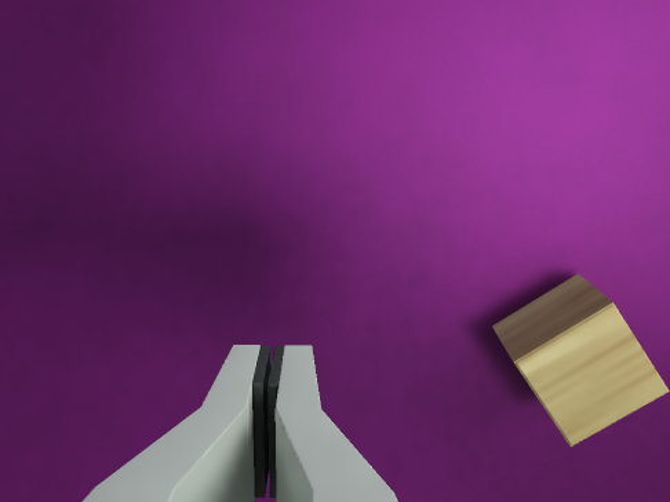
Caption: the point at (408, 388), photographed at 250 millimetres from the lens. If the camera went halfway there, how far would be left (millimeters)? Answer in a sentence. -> That would be 125 millimetres.
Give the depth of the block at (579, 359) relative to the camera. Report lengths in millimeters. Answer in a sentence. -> In camera coordinates, the block at (579, 359) has a depth of 211 millimetres.
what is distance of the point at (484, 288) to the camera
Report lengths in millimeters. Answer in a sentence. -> In camera coordinates, the point at (484, 288) has a depth of 241 millimetres.
